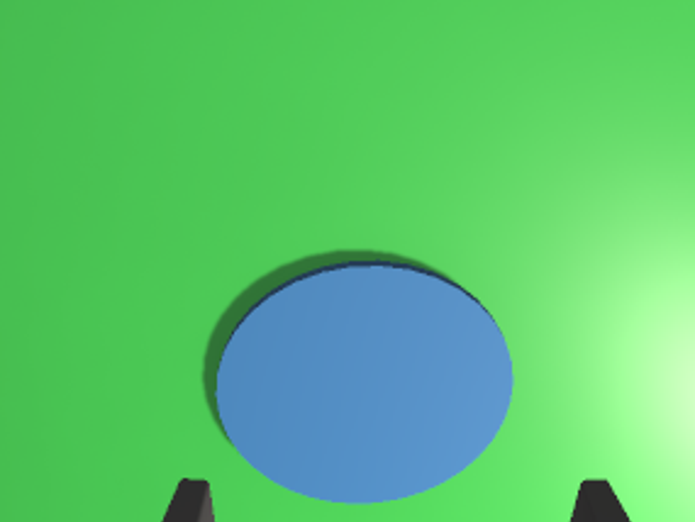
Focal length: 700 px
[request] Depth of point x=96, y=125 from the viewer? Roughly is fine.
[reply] approximately 19 cm
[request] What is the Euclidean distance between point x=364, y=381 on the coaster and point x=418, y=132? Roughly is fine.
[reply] approximately 8 cm
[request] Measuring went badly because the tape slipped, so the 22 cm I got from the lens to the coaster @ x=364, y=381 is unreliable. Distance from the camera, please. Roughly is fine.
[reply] approximately 23 cm
